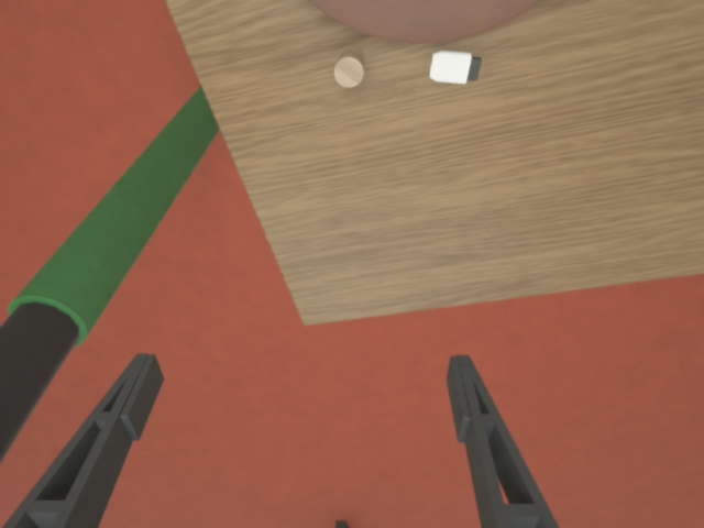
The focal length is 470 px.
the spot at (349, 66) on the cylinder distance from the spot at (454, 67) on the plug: 3.3 in
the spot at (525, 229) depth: 18.3 in
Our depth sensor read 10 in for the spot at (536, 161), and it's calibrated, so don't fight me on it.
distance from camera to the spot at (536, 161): 10 in
